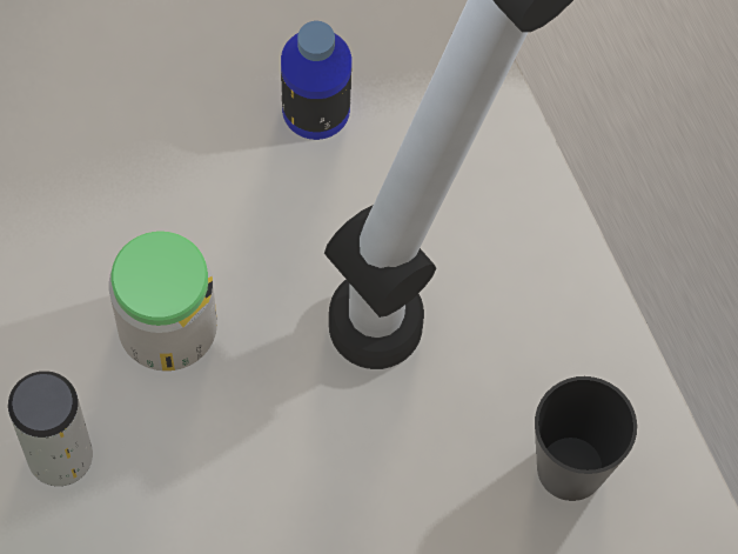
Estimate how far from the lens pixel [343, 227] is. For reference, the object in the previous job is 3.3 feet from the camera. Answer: 5.8 feet
